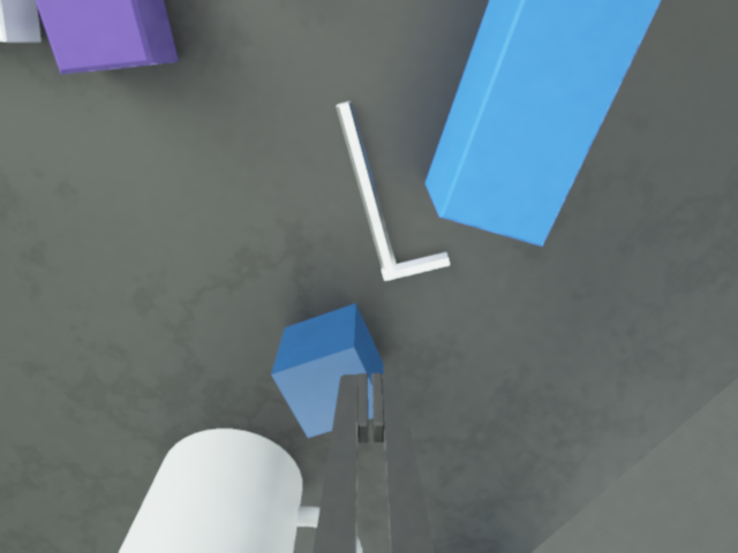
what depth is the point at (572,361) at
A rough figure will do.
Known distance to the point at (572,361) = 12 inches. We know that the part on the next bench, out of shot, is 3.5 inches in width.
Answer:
12 inches
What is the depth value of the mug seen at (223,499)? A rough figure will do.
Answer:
11 inches
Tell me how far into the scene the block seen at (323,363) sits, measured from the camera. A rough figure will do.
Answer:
10 inches
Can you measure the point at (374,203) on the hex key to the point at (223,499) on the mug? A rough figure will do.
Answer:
7 inches
